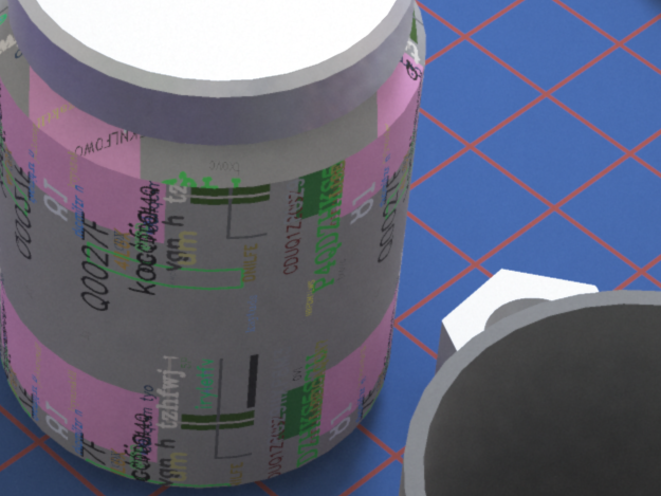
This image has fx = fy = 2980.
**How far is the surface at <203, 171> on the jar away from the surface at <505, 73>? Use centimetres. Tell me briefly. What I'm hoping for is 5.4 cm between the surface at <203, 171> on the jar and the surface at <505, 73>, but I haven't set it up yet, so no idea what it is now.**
roughly 16.2 cm

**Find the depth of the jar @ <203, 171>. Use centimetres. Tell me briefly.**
Looks like 49.5 cm.

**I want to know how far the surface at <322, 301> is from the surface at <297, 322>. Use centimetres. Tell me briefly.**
Somewhere around 0.6 cm.

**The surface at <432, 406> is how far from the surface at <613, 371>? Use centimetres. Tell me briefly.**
roughly 4.3 cm

